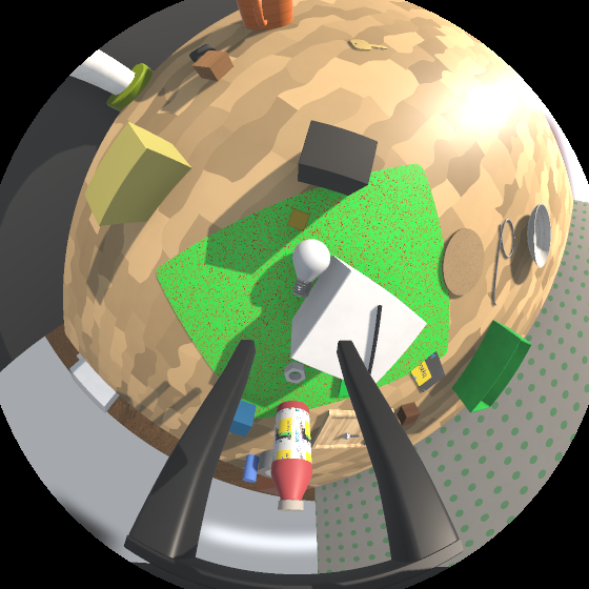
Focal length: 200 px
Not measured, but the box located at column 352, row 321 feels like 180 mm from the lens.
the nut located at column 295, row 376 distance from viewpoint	252 mm
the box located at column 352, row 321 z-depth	146 mm
